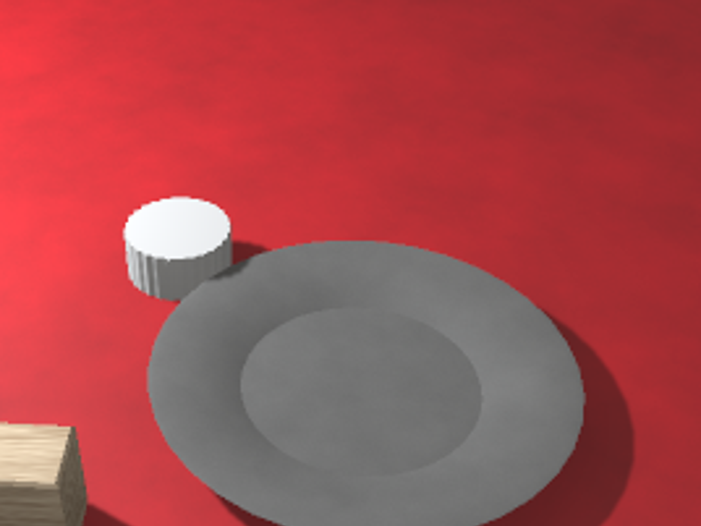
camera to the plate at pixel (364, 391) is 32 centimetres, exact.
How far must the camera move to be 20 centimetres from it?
12 centimetres.
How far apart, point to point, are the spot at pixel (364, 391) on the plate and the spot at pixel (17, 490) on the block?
11.5 centimetres.
